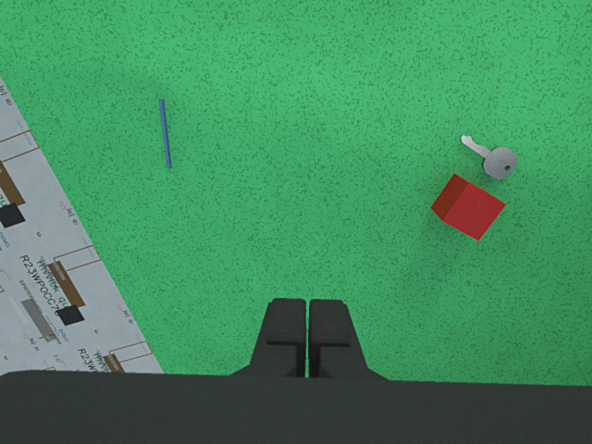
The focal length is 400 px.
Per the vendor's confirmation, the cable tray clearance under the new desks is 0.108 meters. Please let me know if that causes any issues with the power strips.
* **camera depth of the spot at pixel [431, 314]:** 0.352 meters
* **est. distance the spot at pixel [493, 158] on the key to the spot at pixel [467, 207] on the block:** 0.048 meters
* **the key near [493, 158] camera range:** 0.3 meters
